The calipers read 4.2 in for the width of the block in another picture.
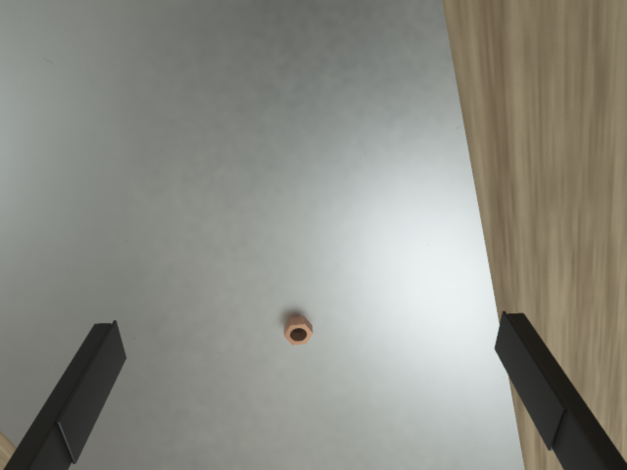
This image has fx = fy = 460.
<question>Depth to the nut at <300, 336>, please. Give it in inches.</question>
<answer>9.3 in</answer>
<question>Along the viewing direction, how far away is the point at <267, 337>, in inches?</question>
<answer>9.5 in</answer>
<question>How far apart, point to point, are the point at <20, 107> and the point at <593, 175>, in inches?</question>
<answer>9.7 in</answer>
